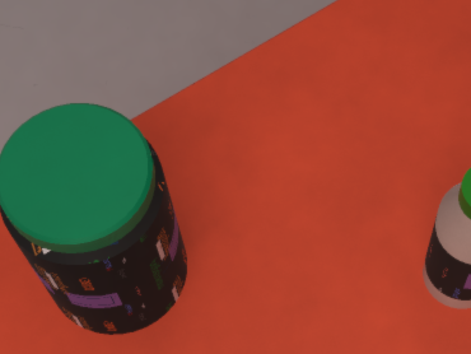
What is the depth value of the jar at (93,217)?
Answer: 515 millimetres
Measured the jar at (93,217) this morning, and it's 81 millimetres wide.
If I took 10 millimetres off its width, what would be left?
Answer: 71 millimetres
